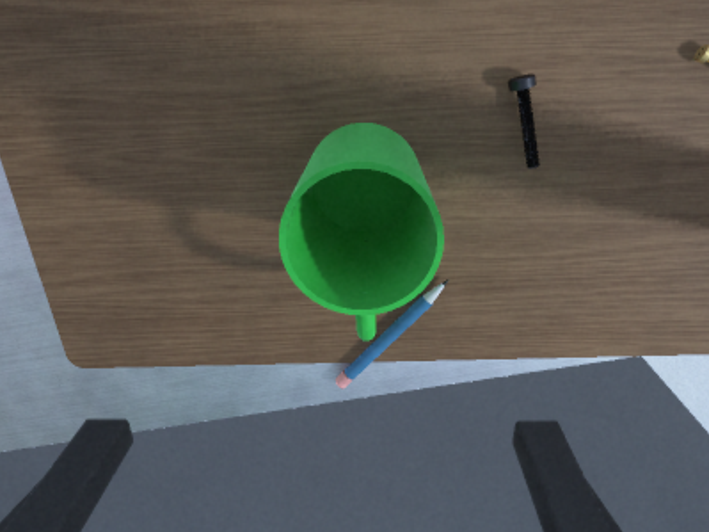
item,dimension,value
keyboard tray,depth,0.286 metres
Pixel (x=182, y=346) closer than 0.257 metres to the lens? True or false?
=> False
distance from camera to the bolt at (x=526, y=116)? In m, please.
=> 0.28 metres
